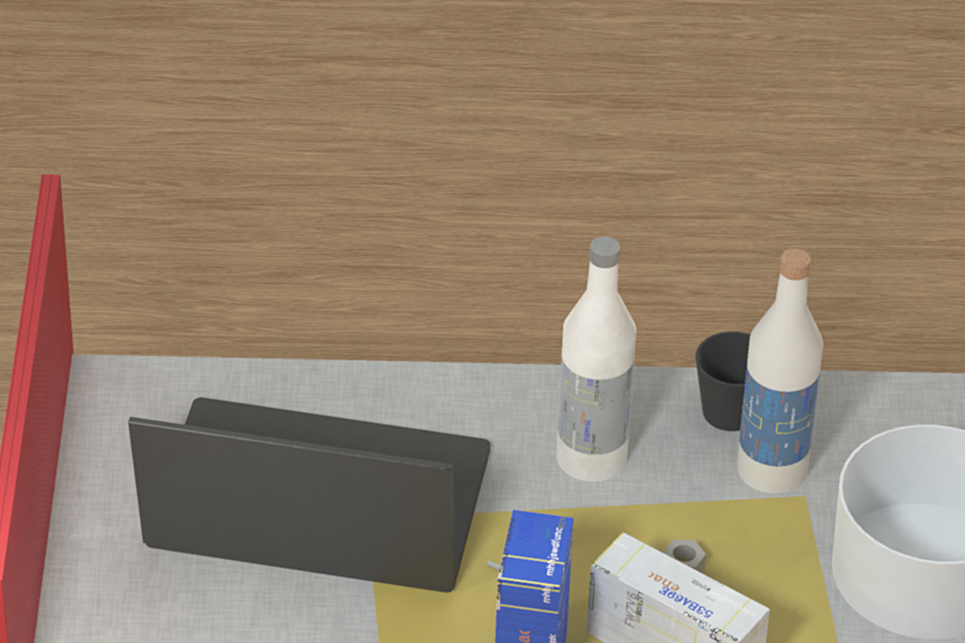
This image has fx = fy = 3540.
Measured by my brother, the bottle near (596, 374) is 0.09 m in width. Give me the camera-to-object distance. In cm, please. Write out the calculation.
Actual size = 9.0 cm, as given
Opposite edges: (561, 356), (634, 360)
Size in the image = √((634 − 561)² + (360 − 356)²) = 73 px
Depth = focal length × actual size / size in the image = 3540 × 9.0 / 73 = 436.4 cm
